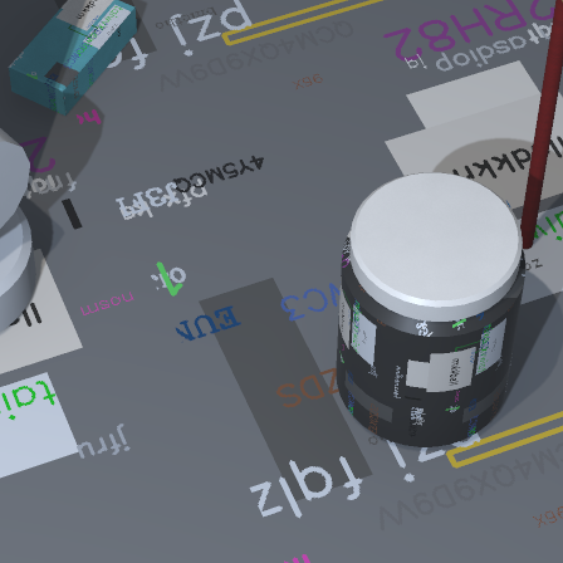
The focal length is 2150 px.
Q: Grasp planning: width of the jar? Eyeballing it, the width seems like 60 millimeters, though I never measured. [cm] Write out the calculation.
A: Distance from the camera ≈ 97.7 cm
Edges: (340, 300), (516, 318)
Span in pixels = √((516 - 340)² + (318 - 300)²) = 177 px
Real span = distance from the camera · span in pixels / focal length = 97.7 · 177 / 2150 = 8.0 cm
